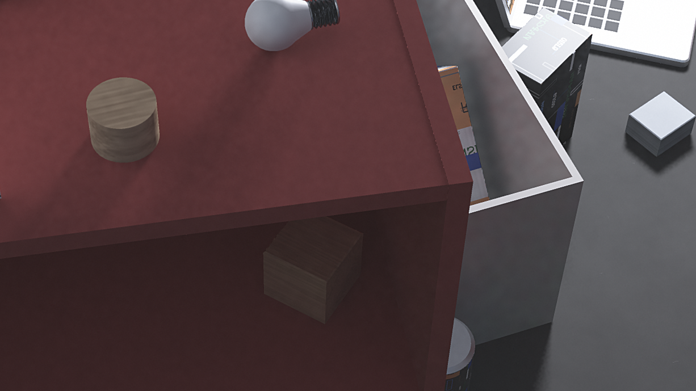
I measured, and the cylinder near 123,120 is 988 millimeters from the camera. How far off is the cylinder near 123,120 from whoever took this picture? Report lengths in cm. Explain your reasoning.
Distance from the camera = 98.8 cm (your figure)
Answer: 98.8 cm
